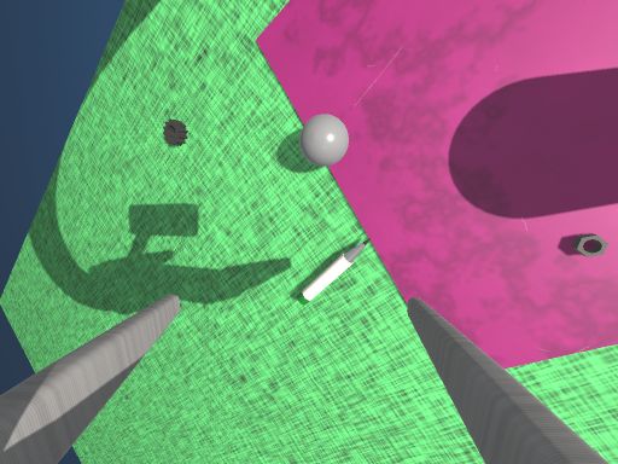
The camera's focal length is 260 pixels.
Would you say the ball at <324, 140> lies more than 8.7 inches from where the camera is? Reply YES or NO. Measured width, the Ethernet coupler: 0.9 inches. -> NO
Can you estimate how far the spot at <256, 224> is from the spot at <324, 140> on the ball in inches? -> The distance is about 4.9 inches.
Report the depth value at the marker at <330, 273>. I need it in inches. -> Around 9.2 inches.
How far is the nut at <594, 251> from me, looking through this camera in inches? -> Maybe 6.4 inches.
